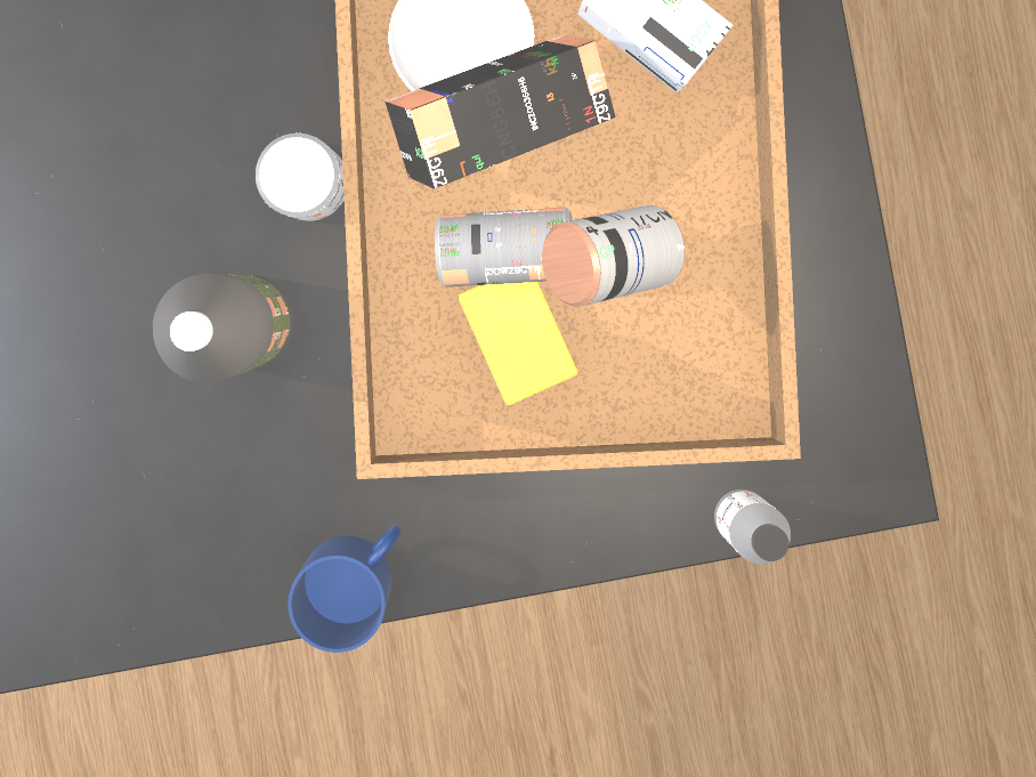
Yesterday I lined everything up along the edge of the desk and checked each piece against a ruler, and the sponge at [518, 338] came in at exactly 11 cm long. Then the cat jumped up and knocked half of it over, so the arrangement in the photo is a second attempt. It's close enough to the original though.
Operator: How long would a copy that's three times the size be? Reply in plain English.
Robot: It works out to 33 cm.
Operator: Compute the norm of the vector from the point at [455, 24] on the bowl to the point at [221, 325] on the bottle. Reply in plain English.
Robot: The direct distance between the point at [455, 24] on the bowl and the point at [221, 325] on the bottle works out to 44 cm.
